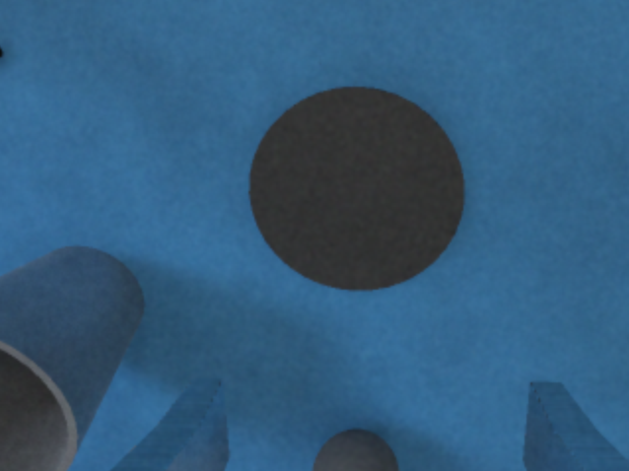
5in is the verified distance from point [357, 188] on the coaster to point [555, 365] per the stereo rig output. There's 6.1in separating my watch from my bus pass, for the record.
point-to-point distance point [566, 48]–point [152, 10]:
6in.
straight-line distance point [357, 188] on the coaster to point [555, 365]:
5in.
